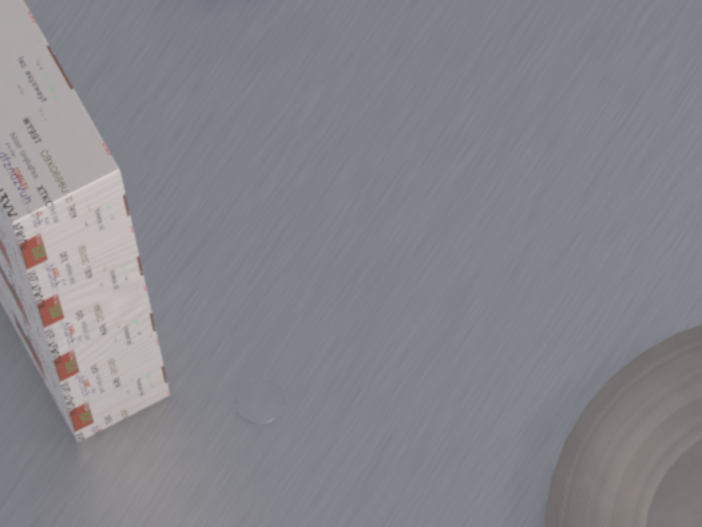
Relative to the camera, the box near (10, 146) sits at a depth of 1.8 m.
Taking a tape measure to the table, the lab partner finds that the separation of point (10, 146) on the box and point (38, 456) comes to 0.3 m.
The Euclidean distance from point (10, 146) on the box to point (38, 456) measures 0.3 m.
